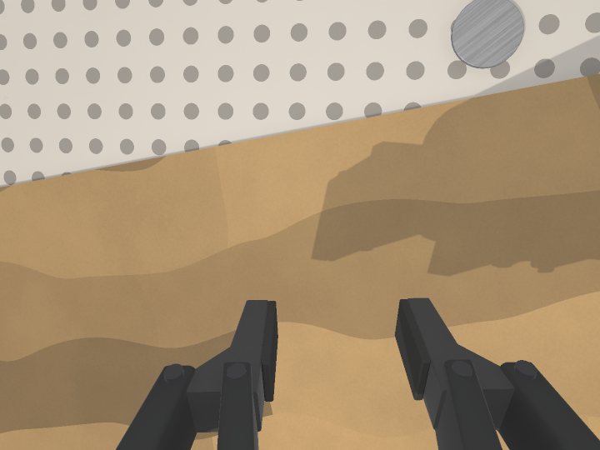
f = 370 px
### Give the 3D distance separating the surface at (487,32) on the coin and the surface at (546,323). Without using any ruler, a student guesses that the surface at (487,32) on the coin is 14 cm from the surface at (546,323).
about 10.6 cm

